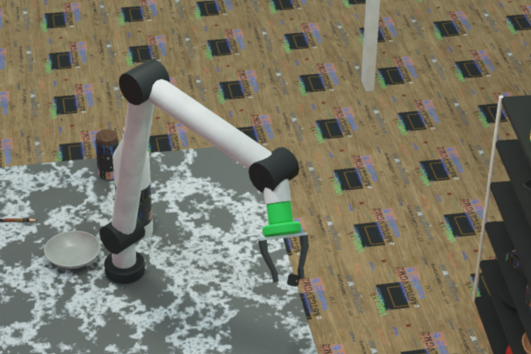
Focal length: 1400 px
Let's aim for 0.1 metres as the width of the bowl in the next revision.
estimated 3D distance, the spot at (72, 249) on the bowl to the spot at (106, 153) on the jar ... 0.31 metres.
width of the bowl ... 0.14 metres.
